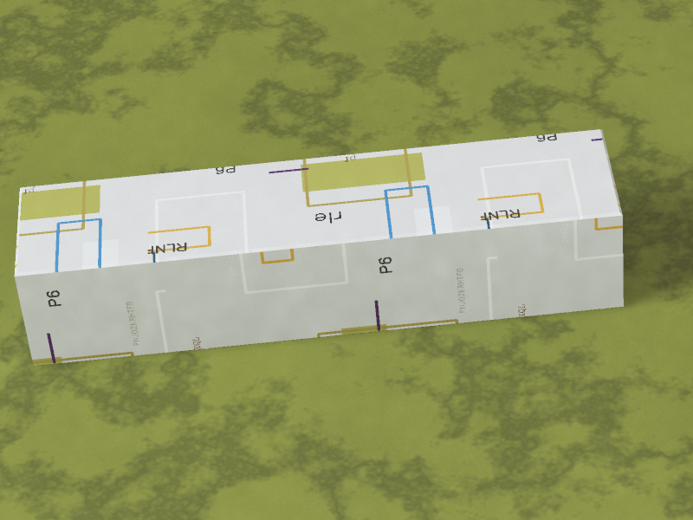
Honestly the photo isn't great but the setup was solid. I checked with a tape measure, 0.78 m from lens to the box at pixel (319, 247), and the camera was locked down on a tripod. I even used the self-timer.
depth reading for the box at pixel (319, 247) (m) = 0.78
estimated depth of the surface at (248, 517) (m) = 0.745
